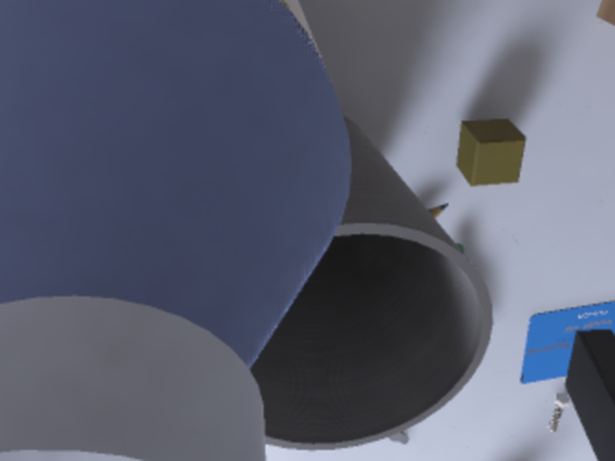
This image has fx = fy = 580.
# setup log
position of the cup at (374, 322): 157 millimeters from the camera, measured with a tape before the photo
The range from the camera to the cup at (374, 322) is 157 millimeters.
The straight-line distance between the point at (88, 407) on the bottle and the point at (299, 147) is 33 millimeters.
